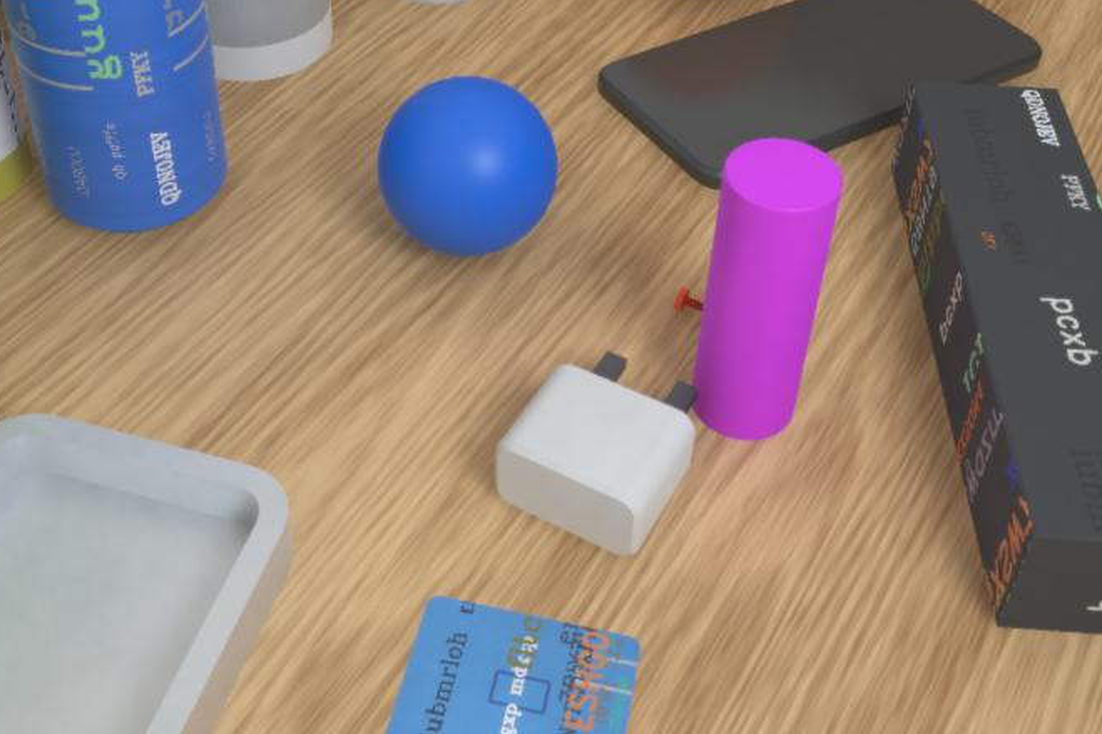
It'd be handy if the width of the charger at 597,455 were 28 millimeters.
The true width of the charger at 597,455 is 44 millimeters.
